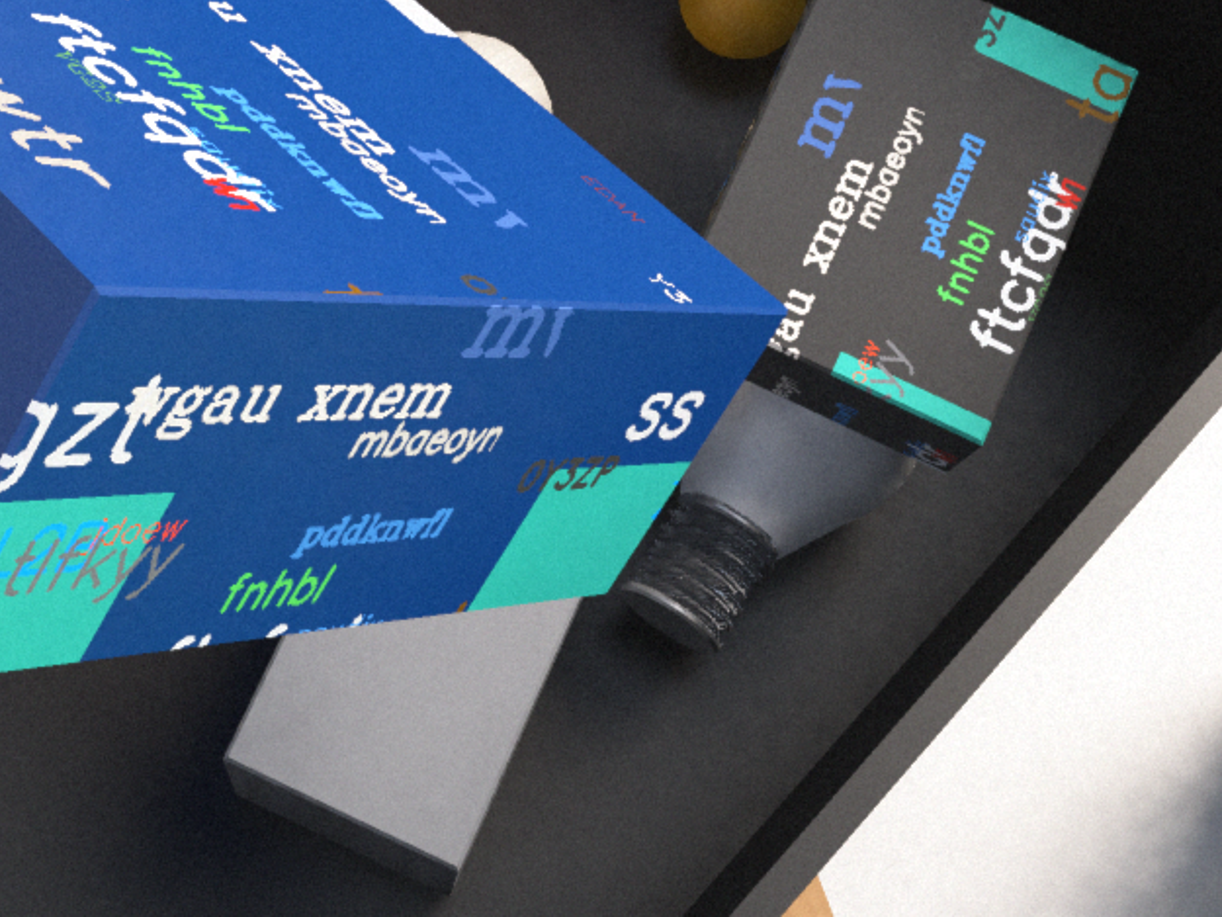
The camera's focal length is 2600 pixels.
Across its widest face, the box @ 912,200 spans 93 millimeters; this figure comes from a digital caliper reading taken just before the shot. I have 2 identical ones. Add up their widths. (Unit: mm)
186 millimeters
